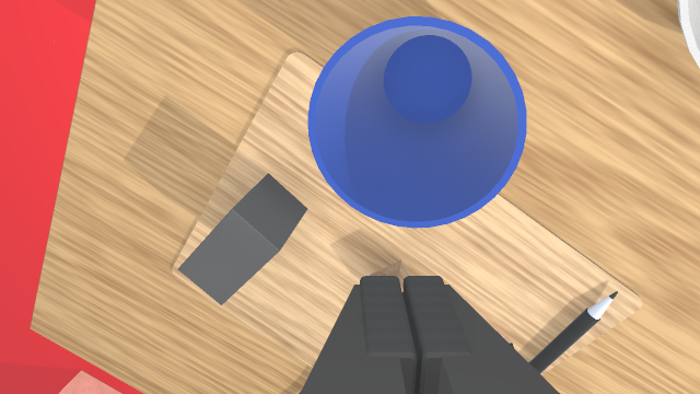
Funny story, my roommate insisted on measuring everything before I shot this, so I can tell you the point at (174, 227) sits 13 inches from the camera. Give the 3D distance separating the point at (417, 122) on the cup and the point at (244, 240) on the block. 5 inches
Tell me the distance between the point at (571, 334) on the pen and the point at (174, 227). 12 inches
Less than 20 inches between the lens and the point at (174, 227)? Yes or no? yes
